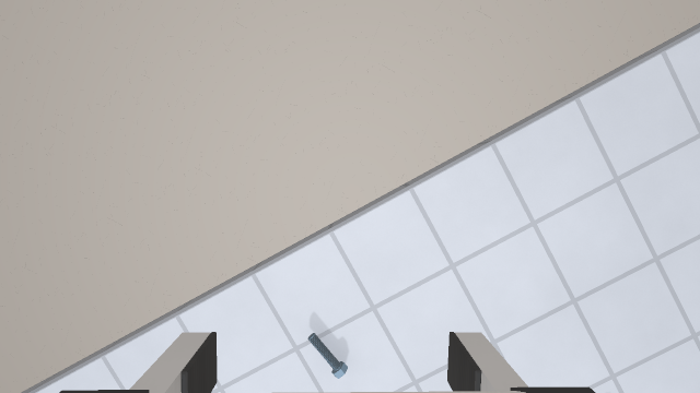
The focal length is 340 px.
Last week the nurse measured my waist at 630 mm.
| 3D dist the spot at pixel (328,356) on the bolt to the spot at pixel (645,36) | 1127 mm |
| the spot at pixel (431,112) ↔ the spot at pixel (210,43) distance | 601 mm |
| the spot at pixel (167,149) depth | 900 mm |
